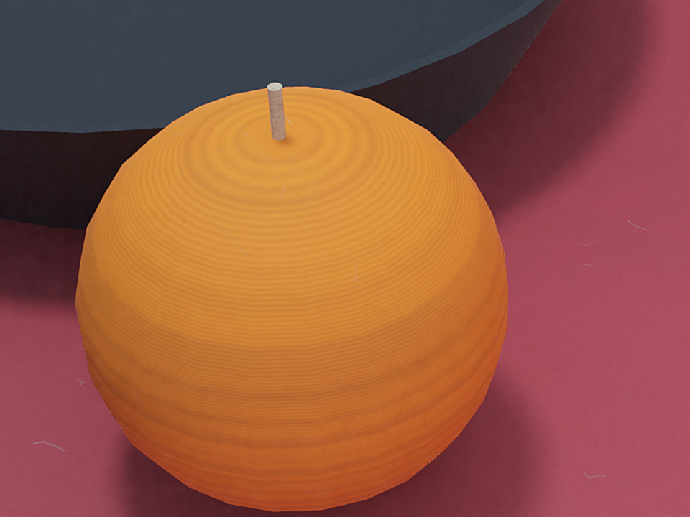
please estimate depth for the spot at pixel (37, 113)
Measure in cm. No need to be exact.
42 centimetres

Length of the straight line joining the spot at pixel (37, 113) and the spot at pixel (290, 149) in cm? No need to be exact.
15 centimetres

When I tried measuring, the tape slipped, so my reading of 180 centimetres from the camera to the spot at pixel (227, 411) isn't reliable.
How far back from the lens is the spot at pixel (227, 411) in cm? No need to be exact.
28 centimetres

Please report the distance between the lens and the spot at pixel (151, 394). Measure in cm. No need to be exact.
29 centimetres

